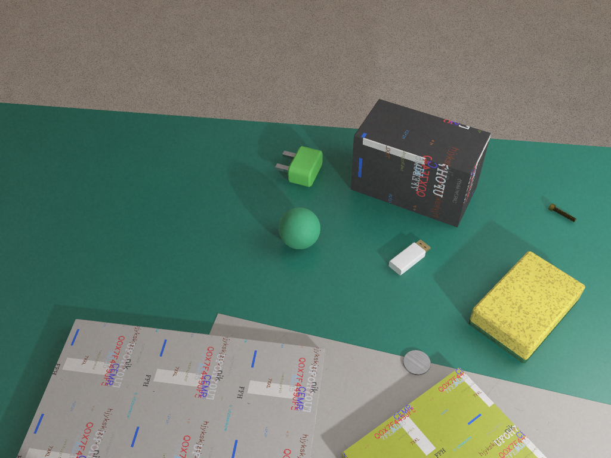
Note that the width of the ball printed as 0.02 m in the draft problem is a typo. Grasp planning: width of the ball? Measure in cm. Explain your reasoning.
Distance ≈ 65.9 cm
Edge pixels: (278, 228), (320, 228)
Size in pixels = 320 - 278 = 42 px
Focal length ≈ 660 px
Actual size = distance × size in pixels / focal length = 65.9 × 42 / 660 = 4.2 cm
